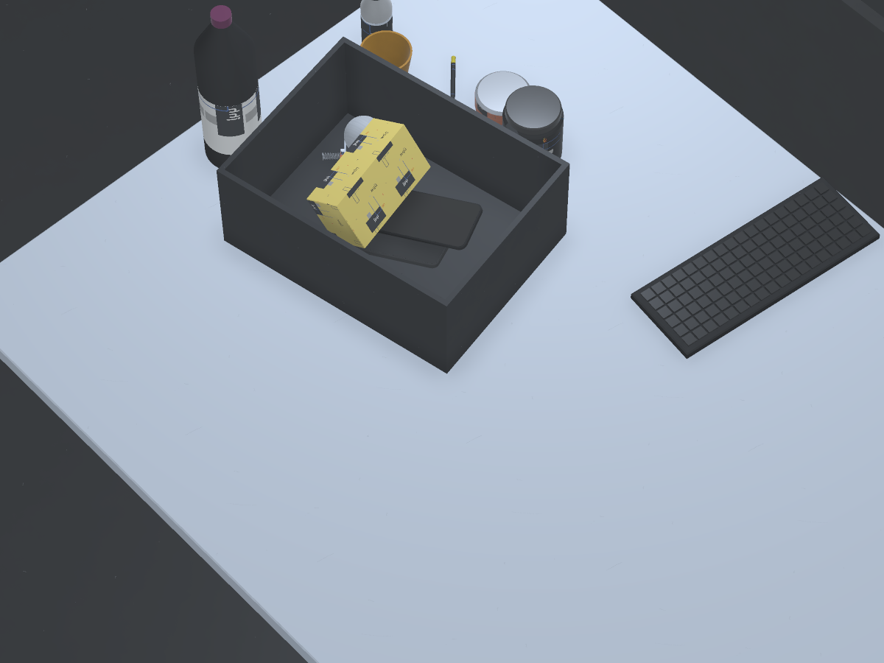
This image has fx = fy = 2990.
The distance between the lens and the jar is 4.35 meters.
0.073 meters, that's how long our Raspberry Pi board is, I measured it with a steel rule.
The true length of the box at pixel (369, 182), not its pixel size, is 0.18 meters.
